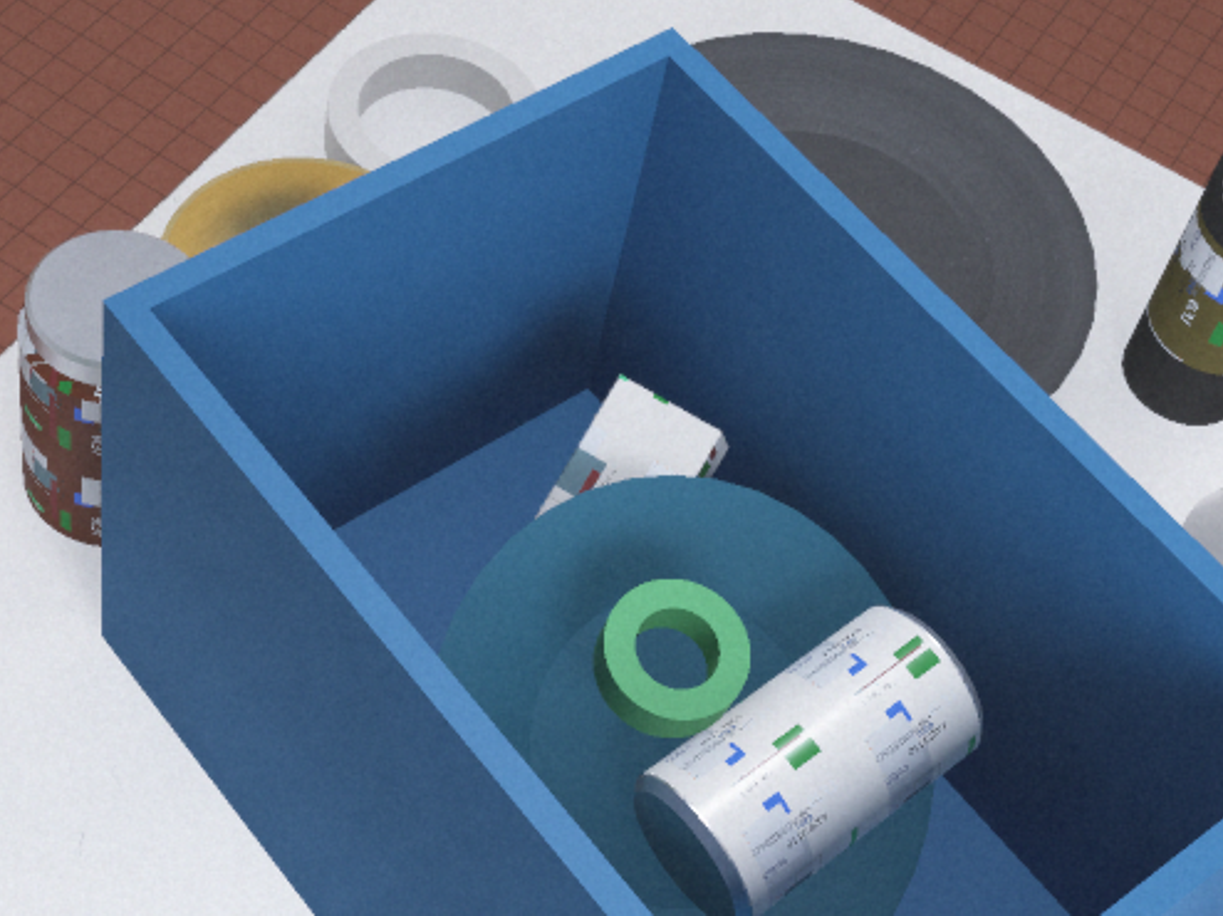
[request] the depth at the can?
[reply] Roughly 36.9 inches.
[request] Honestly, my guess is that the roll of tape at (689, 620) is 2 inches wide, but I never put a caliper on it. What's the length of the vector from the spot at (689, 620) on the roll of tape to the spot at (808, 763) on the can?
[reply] Roughly 2.8 inches.
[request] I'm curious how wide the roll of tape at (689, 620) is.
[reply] Roughly 2.1 inches.
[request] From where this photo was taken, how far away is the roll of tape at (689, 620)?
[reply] Roughly 38 inches.
